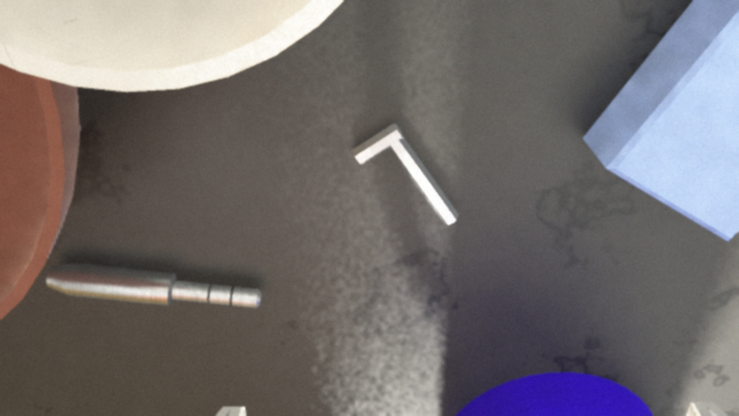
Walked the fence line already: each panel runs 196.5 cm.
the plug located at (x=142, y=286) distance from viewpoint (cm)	21.2
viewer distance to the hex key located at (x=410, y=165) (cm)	19.6
